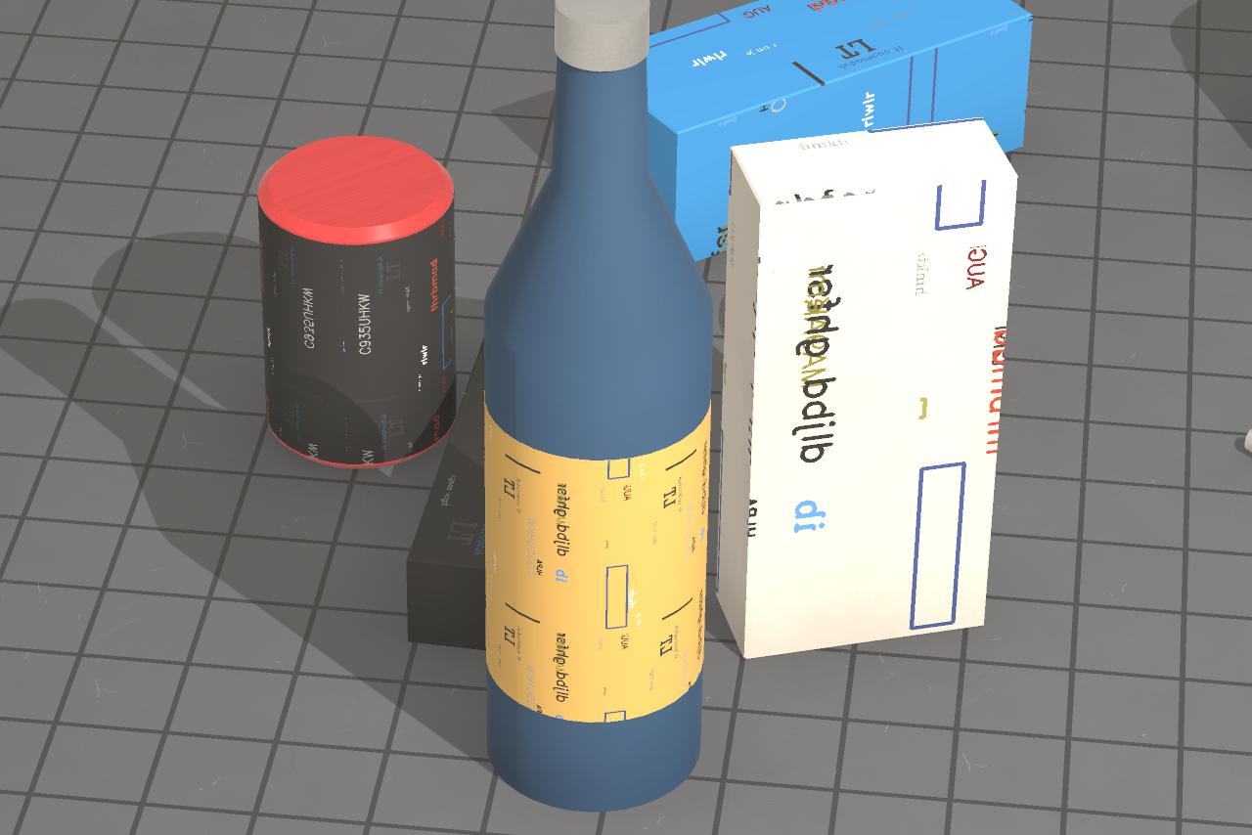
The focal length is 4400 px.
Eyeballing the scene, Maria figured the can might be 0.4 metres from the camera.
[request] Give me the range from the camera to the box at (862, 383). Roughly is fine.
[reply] 1.5 metres
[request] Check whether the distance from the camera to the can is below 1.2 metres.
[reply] no
